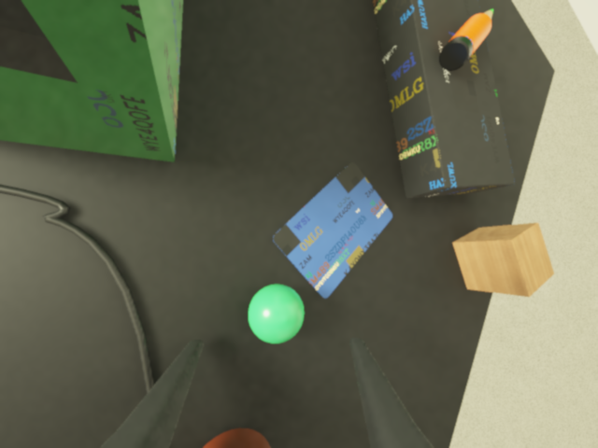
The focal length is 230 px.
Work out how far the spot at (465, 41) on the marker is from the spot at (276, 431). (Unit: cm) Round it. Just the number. 27
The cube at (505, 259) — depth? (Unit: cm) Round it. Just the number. 18
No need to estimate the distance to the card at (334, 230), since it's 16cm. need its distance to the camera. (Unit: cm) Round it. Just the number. 16
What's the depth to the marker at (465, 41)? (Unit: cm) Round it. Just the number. 16
